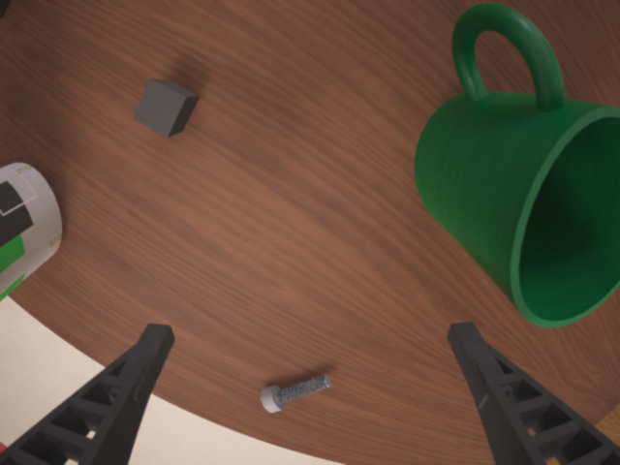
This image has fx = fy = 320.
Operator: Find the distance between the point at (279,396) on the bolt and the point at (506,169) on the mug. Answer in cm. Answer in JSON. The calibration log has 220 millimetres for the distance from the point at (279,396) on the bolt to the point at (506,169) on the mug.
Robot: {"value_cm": 22}
